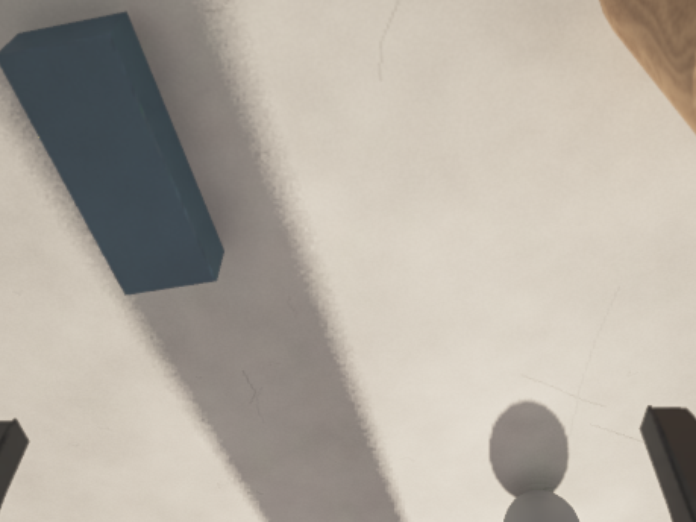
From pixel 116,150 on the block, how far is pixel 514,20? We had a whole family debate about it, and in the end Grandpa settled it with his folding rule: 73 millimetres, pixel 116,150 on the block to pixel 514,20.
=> The straight-line distance between pixel 116,150 on the block and pixel 514,20 is 73 millimetres.
